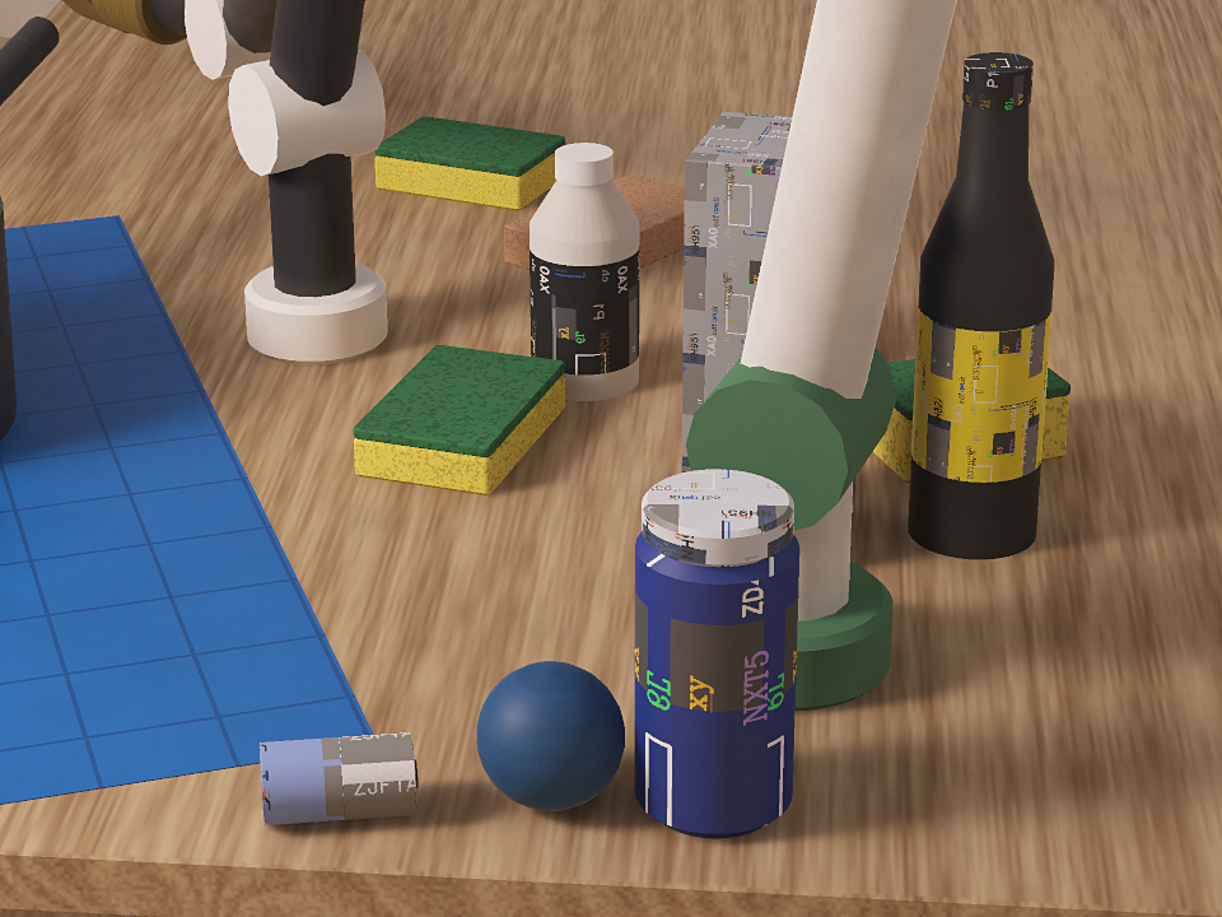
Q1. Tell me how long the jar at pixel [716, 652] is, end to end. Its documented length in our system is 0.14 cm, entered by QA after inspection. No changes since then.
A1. 0.14 cm can't be right. It looks like about 14.4 cm.

